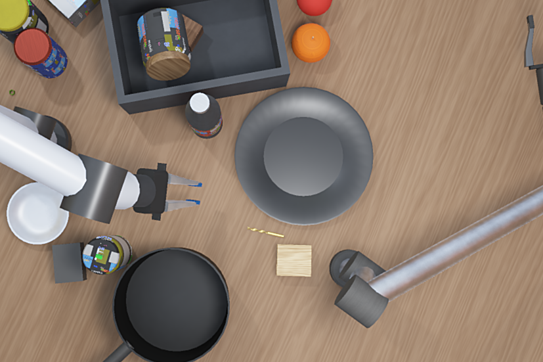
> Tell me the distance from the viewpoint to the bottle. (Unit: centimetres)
118.3 centimetres
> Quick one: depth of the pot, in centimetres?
134.8 centimetres
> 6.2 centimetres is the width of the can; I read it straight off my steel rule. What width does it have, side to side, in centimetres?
6.2 centimetres
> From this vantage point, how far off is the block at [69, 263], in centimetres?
134.9 centimetres
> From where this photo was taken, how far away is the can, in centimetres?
127.8 centimetres
